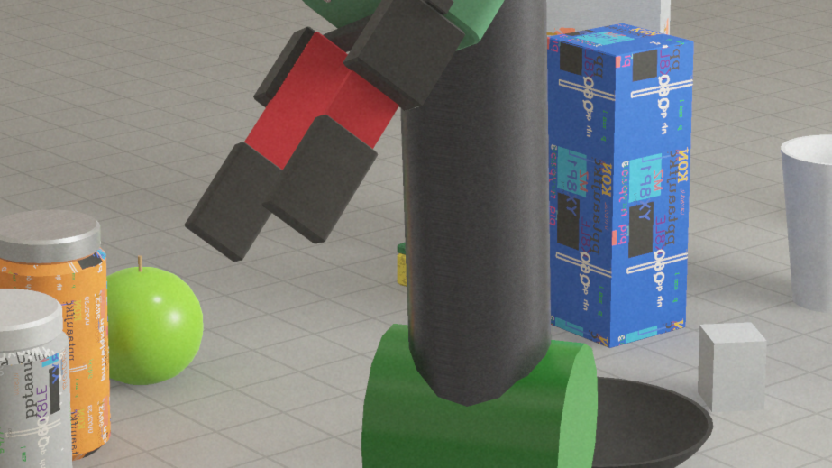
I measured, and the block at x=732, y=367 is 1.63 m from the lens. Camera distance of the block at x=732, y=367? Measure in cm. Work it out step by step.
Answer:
Depth ≈ 163.0 cm (given)
There's nothing to calculate: the depth is 163.0 cm.
